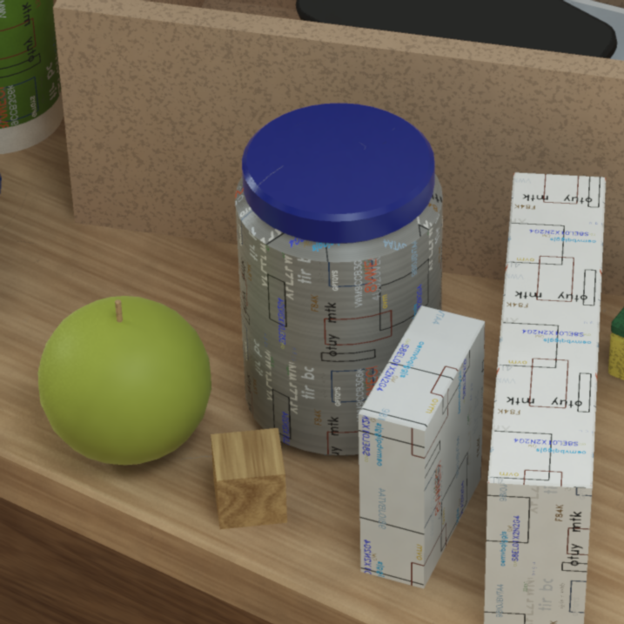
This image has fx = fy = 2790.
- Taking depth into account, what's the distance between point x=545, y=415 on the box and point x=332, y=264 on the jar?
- 0.109 m
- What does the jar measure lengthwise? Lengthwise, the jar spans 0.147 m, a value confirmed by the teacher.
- 0.147 m
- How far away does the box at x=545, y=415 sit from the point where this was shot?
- 1.071 m
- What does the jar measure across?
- 0.083 m
